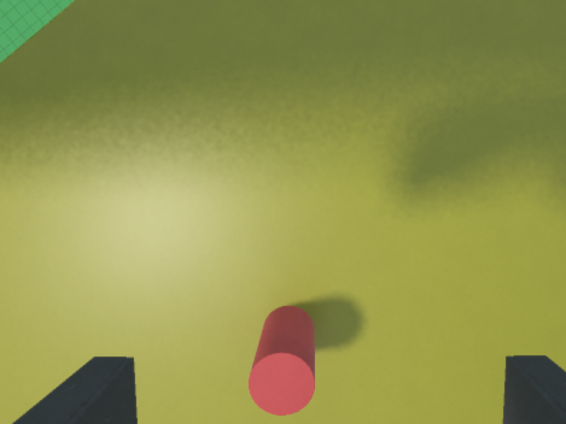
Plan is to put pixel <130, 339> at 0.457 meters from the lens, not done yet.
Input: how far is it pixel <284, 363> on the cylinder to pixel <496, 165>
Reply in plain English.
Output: approx 0.193 meters
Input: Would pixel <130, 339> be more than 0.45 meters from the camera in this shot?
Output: No.
